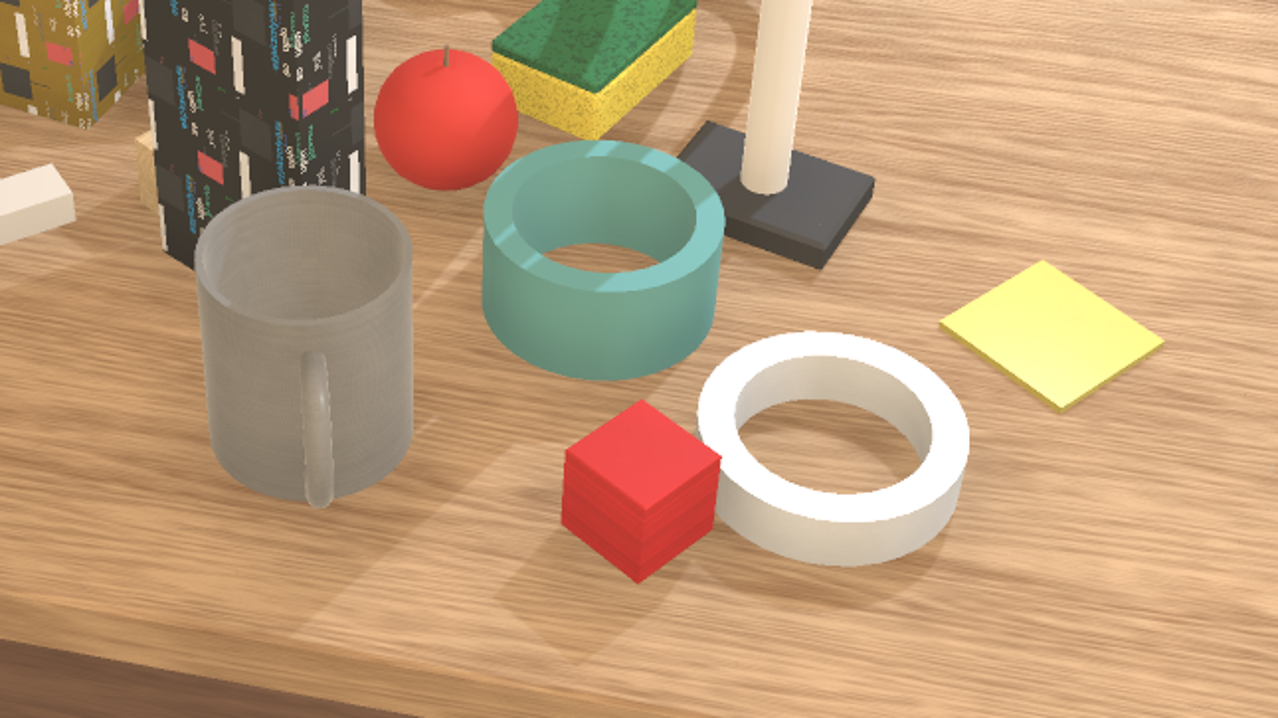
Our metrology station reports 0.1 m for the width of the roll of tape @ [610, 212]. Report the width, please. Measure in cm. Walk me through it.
Actual size = 10.0 cm, as given
No estimate is needed, so the answer is 10.0 cm.
